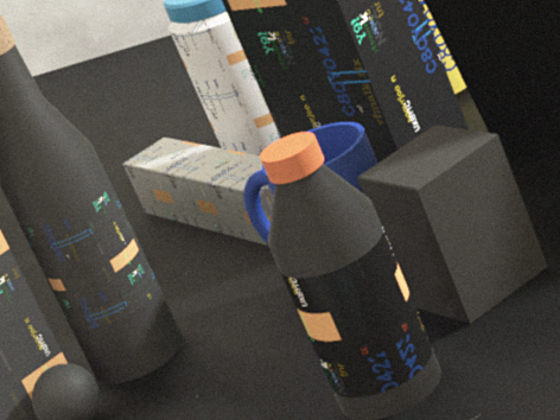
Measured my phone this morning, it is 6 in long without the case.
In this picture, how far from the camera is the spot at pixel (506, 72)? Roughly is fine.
around 44 in

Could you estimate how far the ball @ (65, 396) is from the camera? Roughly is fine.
around 43 in

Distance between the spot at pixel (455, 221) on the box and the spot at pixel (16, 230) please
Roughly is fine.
around 21 in

